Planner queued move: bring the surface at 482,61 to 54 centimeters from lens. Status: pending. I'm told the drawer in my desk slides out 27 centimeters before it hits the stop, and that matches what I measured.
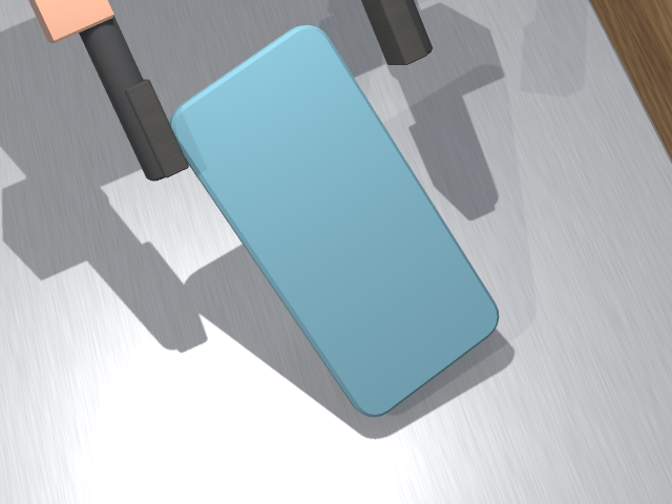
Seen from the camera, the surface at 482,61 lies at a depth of 66.8 centimeters.
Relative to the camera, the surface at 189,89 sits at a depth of 65.8 centimeters.
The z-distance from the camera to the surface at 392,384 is 55.5 centimeters.
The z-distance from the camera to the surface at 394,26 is 52.7 centimeters.
